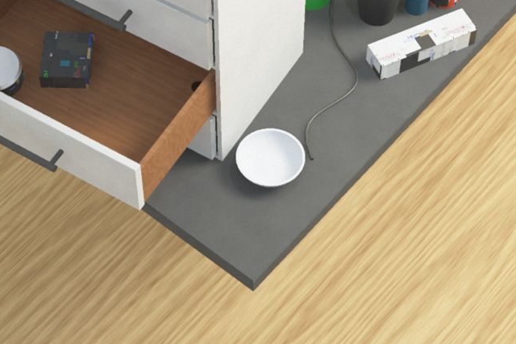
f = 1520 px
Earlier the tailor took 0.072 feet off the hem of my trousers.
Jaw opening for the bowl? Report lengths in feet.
0.3 feet
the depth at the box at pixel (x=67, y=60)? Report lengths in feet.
7.4 feet
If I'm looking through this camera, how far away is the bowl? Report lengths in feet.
7.6 feet
